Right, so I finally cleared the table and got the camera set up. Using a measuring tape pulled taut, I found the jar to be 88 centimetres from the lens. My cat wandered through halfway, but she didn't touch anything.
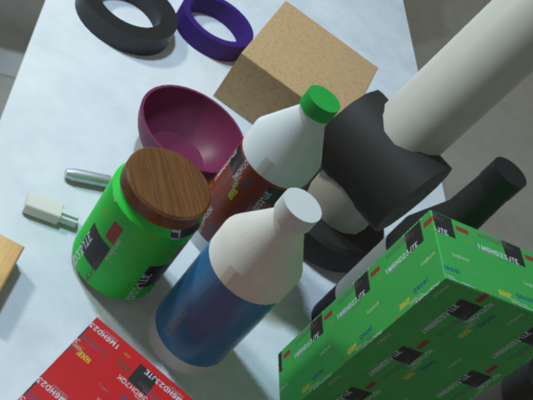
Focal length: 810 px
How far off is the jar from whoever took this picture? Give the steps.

Depth ≈ 88.0 cm (as stated)
There's nothing to calculate: the depth is 88.0 cm.
